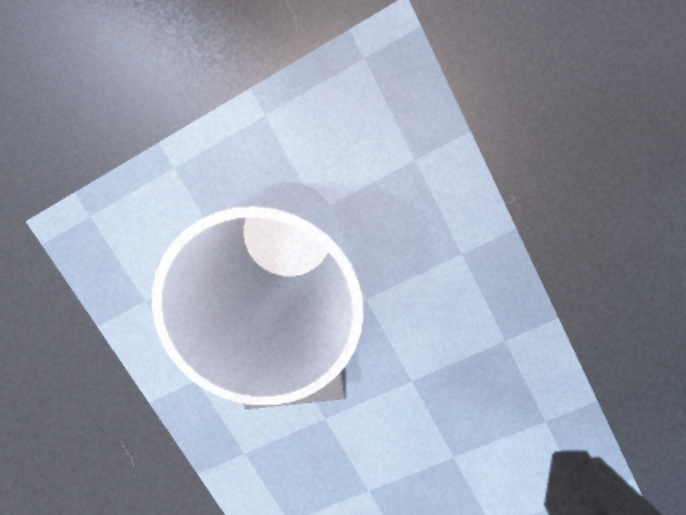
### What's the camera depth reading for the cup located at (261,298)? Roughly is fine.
roughly 26 centimeters

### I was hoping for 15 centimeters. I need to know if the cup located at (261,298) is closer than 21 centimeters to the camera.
no

